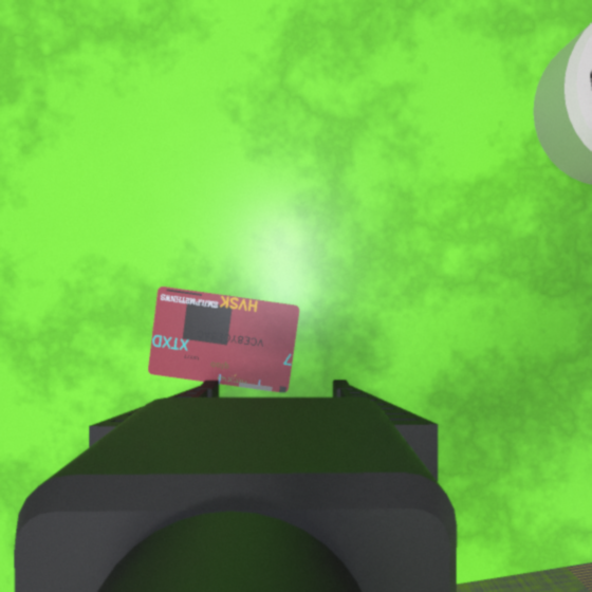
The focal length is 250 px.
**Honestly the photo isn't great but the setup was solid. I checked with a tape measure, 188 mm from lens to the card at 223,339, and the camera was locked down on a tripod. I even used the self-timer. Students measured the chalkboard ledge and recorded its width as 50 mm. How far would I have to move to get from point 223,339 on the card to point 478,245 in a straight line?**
204 mm

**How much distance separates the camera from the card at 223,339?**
Depth: 188 mm.

